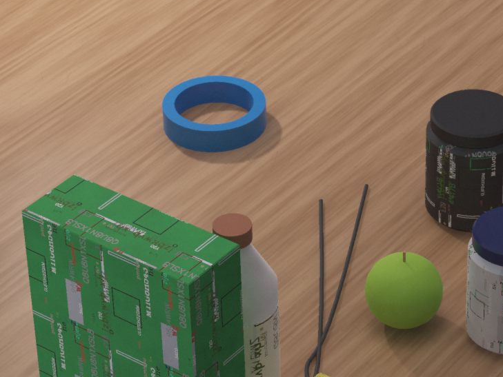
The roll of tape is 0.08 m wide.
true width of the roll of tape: 0.08 m
